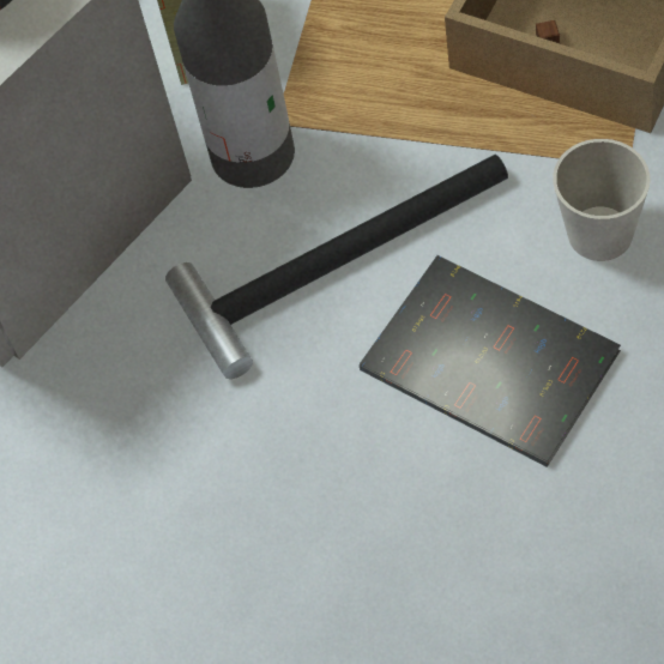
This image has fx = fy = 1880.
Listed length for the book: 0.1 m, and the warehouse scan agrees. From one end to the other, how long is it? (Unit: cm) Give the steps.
True size ~ 10.0 cm (as stated)
There's nothing to calculate: the length is 10.0 cm.
